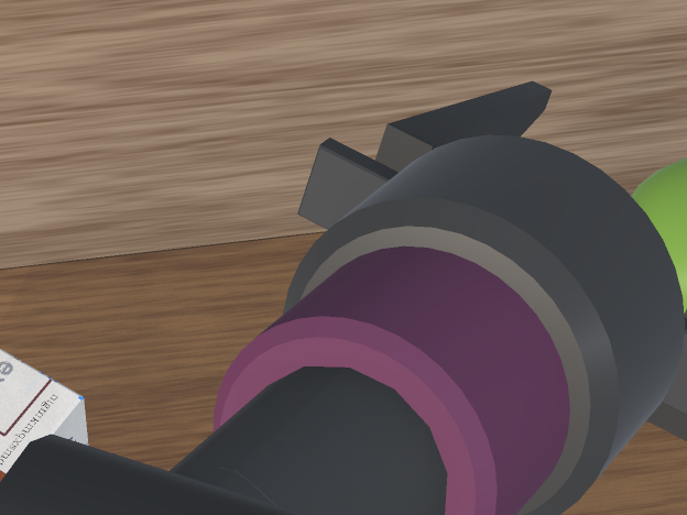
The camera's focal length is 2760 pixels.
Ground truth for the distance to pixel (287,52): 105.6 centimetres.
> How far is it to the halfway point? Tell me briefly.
That would be 52.8 centimetres.
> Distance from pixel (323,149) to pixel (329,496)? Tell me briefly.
14.2 centimetres
